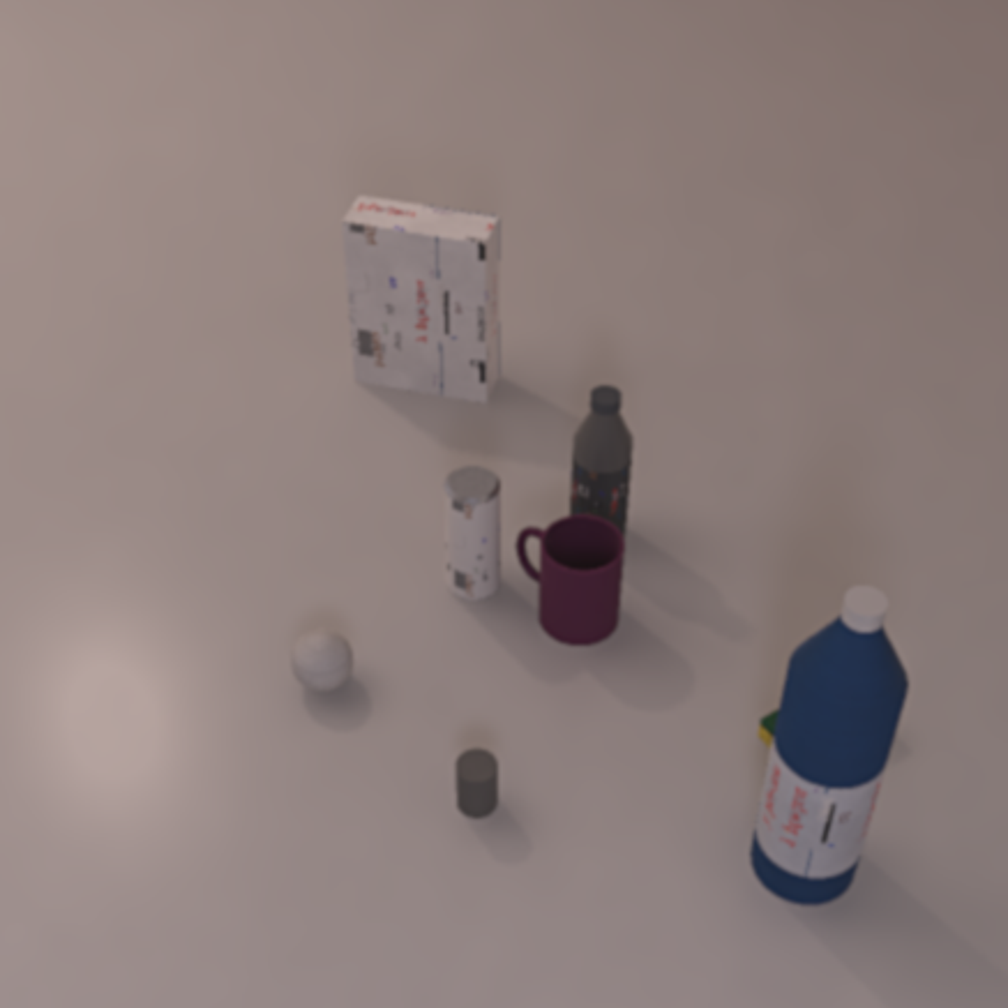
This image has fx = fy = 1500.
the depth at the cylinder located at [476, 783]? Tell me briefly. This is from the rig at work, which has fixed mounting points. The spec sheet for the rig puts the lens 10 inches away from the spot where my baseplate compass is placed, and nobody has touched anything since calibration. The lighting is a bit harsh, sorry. The camera is 48.9 inches from the cylinder located at [476, 783].
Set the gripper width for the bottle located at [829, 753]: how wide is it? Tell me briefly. The bottle located at [829, 753]: about 3.2 inches.
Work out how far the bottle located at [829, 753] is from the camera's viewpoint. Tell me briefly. It's about 42.9 inches away.
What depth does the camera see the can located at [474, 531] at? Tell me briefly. Close to 54.9 inches.
